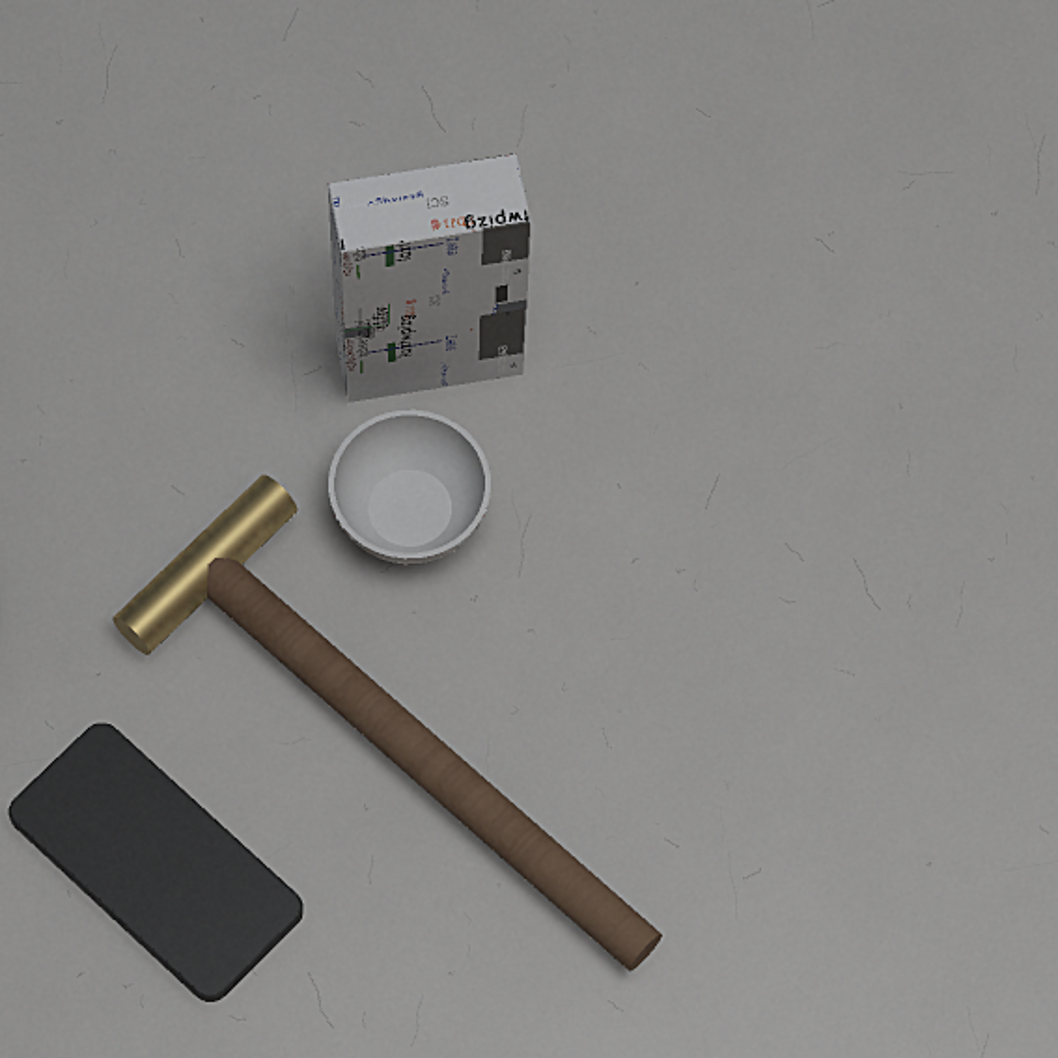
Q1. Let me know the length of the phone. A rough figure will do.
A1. 15 centimeters

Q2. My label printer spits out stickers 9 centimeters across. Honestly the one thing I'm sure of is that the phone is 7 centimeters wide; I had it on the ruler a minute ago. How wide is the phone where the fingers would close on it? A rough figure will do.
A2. 7 centimeters

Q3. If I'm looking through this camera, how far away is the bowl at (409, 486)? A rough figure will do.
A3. 191 centimeters

